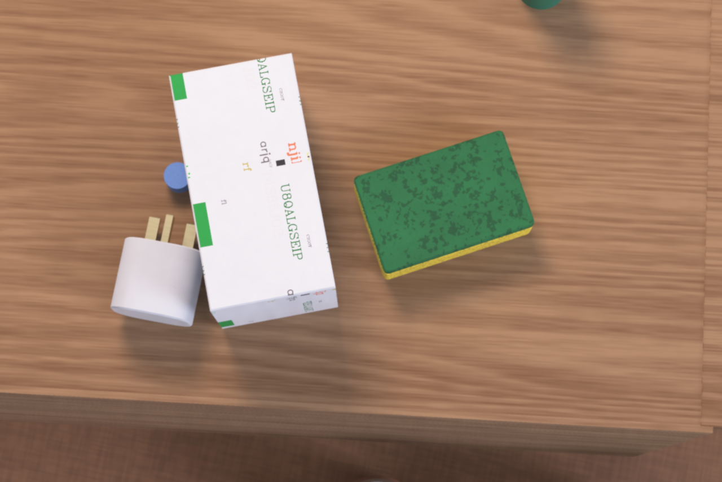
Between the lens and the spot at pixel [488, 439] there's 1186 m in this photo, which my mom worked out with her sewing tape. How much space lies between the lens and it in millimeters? 1186 m can't be right. It looks like about 1186 millimetres.
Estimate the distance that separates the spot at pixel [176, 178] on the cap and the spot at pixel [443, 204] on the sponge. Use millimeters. 156 millimetres
